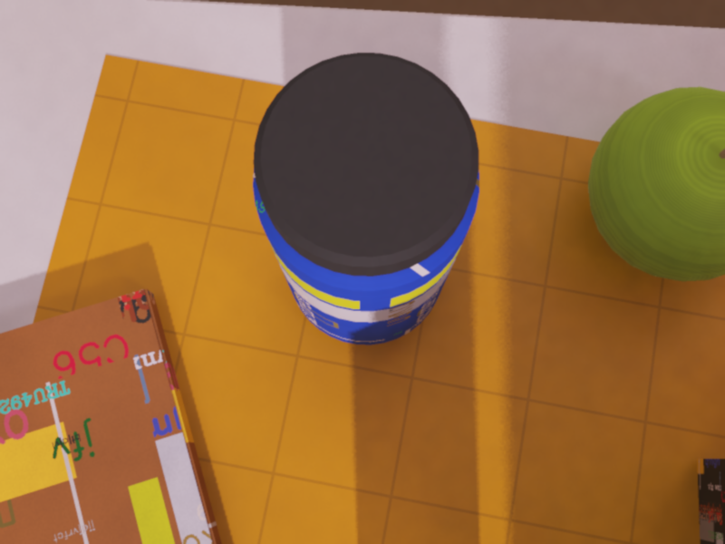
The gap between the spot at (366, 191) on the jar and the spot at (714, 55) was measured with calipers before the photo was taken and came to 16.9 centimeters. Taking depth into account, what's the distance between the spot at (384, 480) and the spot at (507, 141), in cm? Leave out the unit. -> 10.8
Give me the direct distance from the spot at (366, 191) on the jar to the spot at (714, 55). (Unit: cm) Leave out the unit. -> 16.9
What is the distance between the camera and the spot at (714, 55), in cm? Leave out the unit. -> 27.5
